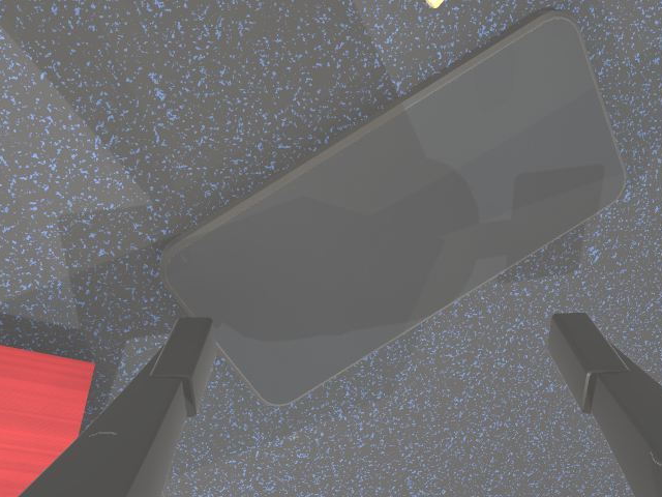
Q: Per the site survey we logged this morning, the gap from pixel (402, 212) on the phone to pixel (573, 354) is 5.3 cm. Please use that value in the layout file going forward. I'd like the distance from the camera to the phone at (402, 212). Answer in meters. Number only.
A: 0.154
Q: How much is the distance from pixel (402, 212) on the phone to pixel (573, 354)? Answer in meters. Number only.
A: 0.053
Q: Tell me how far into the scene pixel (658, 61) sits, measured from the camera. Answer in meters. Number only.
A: 0.161
